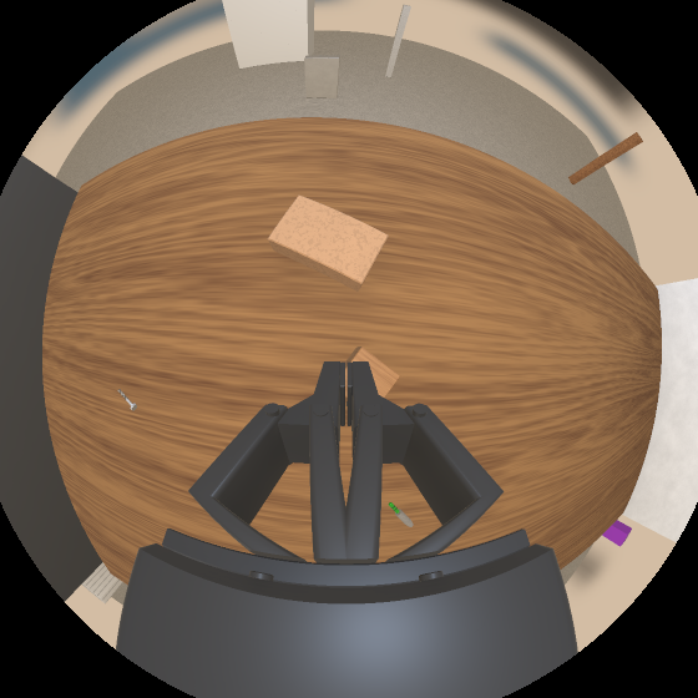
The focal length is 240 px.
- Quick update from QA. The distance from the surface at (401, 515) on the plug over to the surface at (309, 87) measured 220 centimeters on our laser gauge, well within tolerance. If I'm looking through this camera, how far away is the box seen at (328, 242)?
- 14.3 centimeters
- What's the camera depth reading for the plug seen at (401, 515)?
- 16.3 centimeters
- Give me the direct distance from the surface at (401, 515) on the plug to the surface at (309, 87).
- 220 centimeters
